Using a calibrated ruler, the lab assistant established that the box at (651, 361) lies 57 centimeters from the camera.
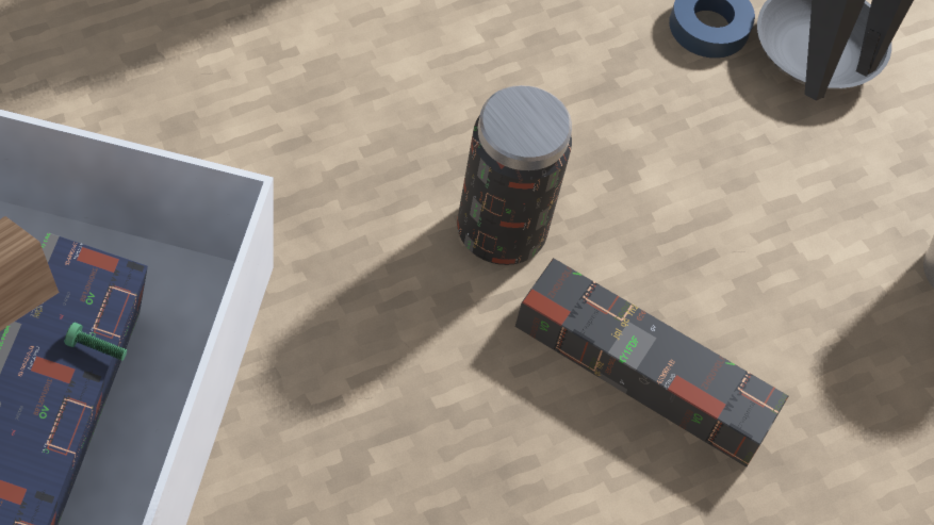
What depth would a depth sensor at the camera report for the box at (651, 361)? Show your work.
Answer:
Distance from the camera ≈ 57.0 cm (your figure)
Answer: 57.0 cm
